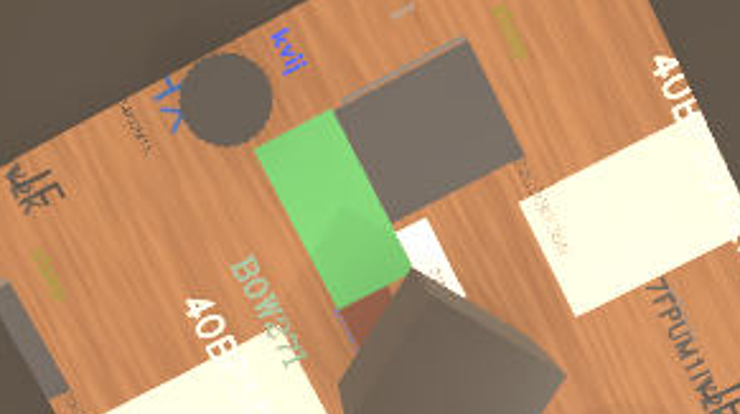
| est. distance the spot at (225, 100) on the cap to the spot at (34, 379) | 0.144 m |
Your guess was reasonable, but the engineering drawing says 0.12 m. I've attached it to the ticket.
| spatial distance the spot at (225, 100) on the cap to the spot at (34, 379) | 0.12 m |
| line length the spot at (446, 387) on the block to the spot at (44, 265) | 0.141 m |
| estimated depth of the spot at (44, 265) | 0.368 m |
